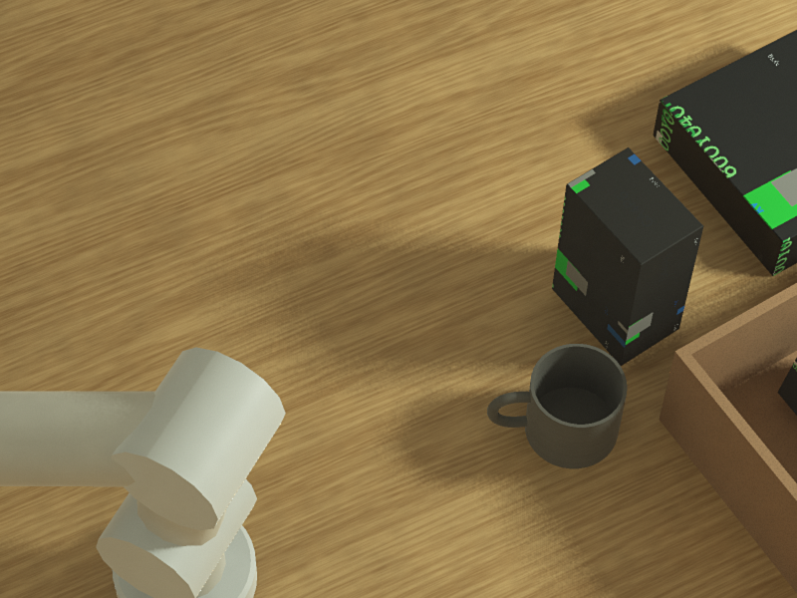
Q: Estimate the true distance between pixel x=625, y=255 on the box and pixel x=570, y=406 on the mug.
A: 0.17 m
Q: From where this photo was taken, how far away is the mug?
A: 1.94 m
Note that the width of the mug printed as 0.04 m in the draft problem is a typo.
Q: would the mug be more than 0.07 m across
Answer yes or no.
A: Yes
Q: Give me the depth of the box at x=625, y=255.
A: 1.84 m
